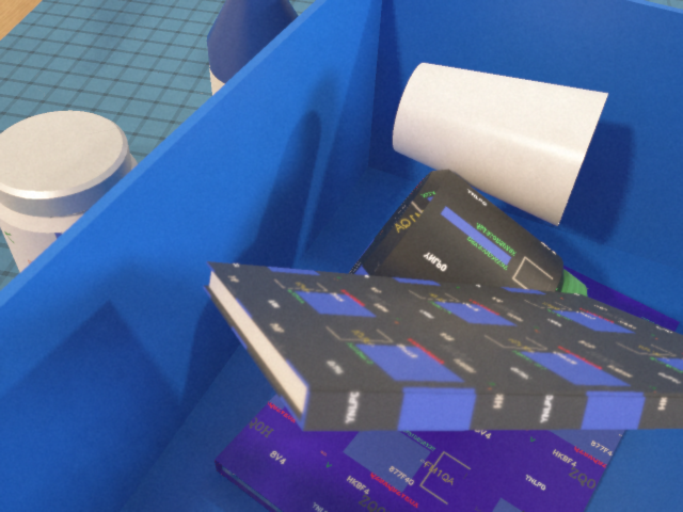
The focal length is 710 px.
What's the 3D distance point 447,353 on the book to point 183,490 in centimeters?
21.3 cm
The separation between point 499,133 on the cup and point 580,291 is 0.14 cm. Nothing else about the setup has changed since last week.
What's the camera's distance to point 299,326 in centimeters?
19.6 cm
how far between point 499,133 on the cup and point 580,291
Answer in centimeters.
Roughly 8.5 cm. The 0.14 cm figure must have the wrong number or unit.
